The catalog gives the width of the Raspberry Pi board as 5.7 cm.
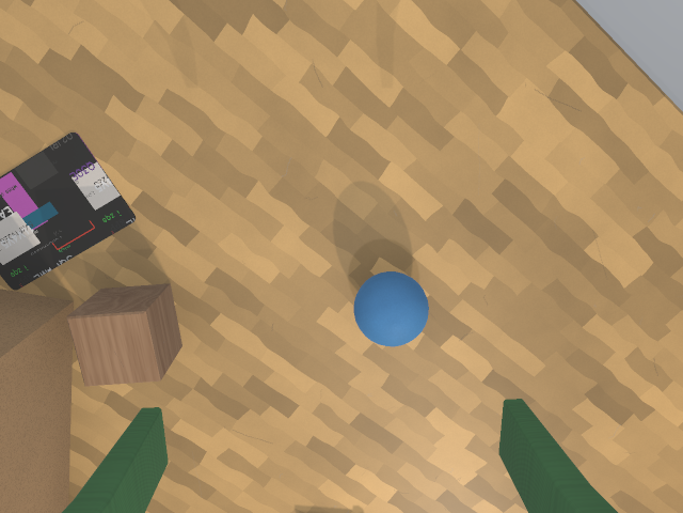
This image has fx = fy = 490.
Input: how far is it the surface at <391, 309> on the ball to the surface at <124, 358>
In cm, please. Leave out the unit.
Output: 13.7
